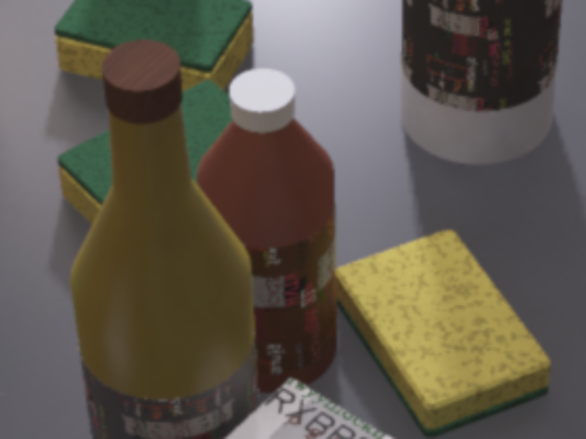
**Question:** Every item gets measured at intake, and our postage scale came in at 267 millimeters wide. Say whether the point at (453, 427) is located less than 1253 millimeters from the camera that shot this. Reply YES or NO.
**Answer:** YES.

